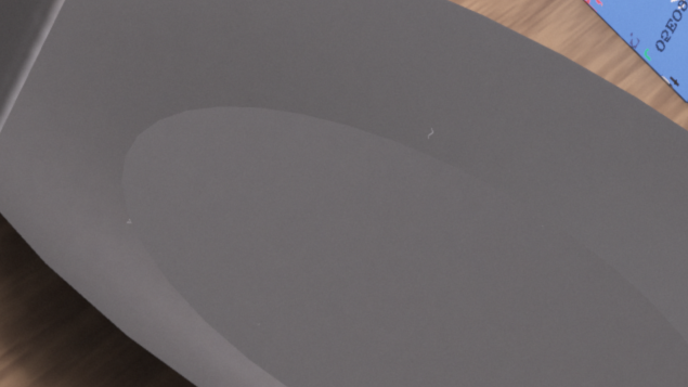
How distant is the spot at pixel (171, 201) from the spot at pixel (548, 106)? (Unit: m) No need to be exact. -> Roughly 0.12 meters in a straight line.
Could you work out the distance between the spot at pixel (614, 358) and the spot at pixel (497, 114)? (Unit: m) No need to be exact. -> About 0.08 meters.
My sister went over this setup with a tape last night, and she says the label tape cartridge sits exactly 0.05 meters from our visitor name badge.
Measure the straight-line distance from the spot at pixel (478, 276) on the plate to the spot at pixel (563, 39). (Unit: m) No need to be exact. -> About 0.15 meters.
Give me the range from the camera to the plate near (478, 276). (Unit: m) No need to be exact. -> Roughly 0.54 meters.
